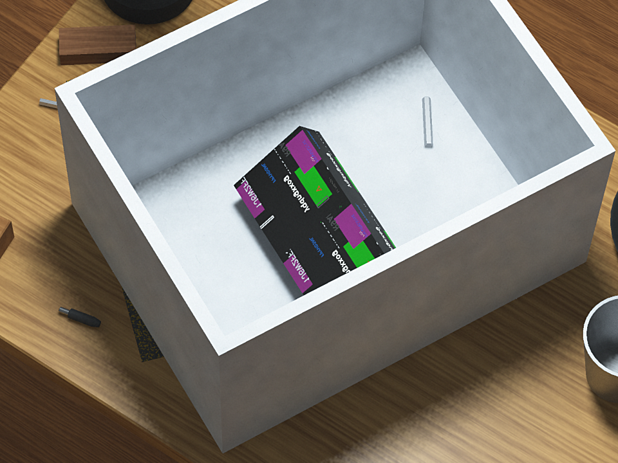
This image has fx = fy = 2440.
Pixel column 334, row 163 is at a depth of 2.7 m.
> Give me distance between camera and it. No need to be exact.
2.7 m
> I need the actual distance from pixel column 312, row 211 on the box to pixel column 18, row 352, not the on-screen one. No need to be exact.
about 0.4 m
